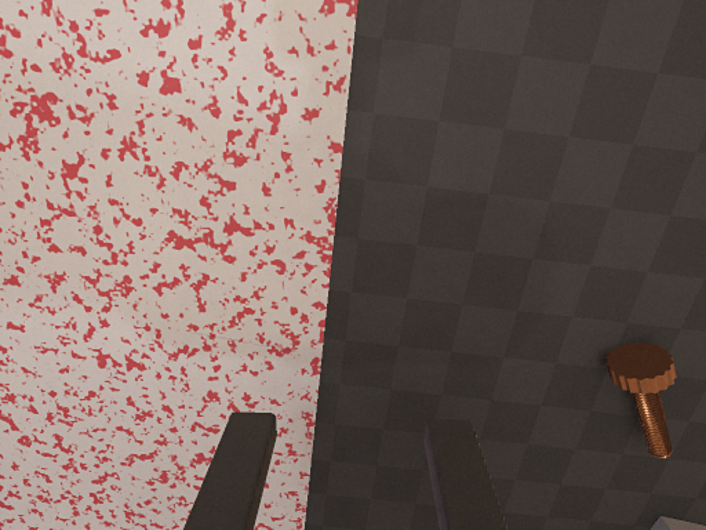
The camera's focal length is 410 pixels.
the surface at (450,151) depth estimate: 0.126 m
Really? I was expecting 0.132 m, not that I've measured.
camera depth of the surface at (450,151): 0.126 m
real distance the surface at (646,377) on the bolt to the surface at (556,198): 0.065 m
